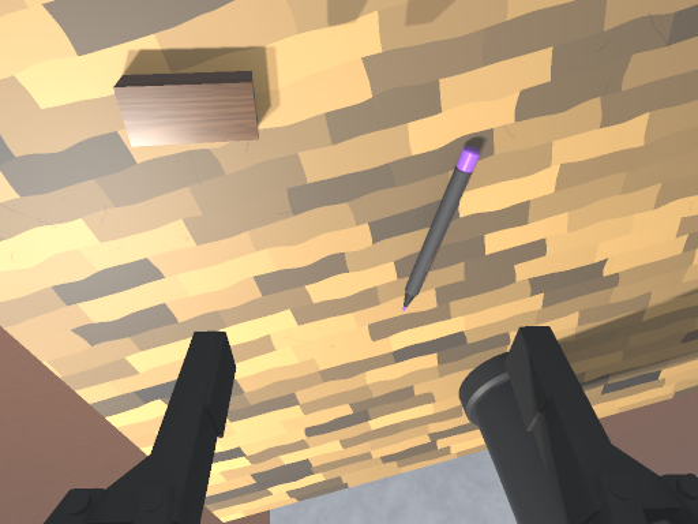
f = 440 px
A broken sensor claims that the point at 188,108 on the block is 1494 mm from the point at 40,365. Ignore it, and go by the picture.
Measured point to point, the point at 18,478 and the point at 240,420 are 1693 mm apart.
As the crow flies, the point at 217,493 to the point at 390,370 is 225 mm.
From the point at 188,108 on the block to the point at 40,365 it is 1340 mm.
